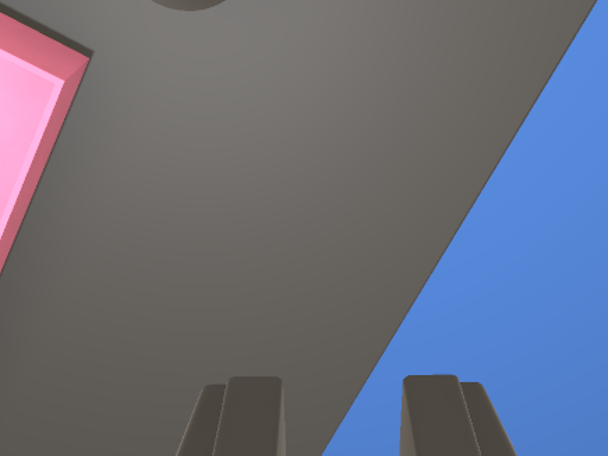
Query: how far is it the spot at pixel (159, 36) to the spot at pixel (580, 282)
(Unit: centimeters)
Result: The distance is about 127 centimeters.
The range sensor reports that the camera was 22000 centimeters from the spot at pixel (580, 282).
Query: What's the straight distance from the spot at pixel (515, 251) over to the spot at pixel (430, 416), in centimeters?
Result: approx 138 centimeters
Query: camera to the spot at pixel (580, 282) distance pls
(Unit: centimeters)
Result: About 143 centimeters, going by the photo. Is 22000 centimeters a typo?
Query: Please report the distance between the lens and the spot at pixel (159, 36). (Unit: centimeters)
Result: The camera is 36 centimeters from the spot at pixel (159, 36).
